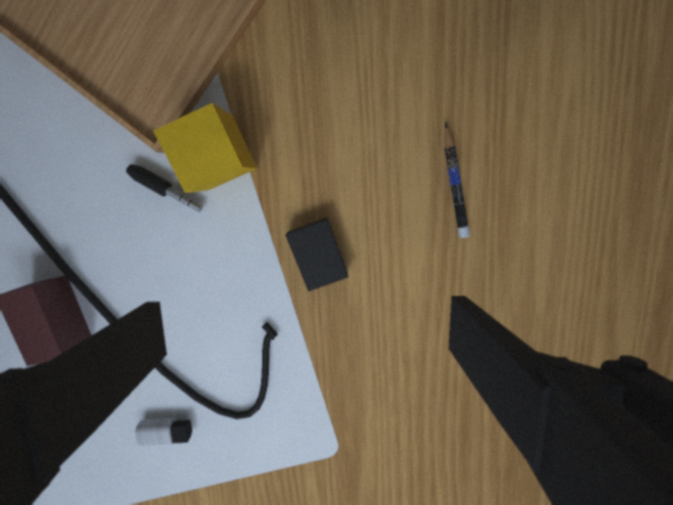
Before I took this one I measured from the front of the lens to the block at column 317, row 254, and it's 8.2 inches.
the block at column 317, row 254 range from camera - 8.2 inches
